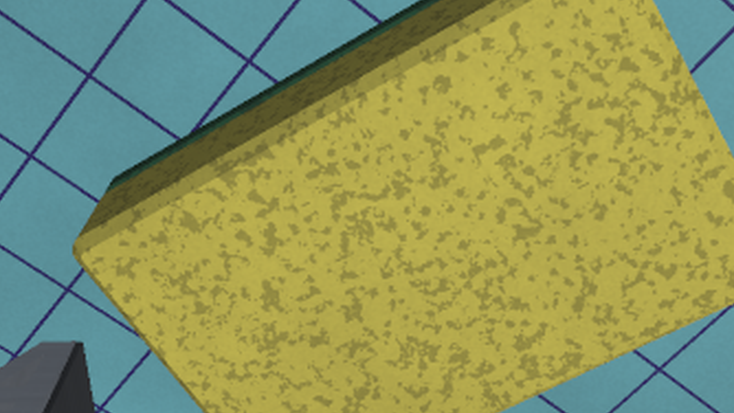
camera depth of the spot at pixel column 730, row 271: 0.173 metres
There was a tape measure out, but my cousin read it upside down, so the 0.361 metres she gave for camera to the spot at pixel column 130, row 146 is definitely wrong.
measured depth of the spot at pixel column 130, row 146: 0.199 metres
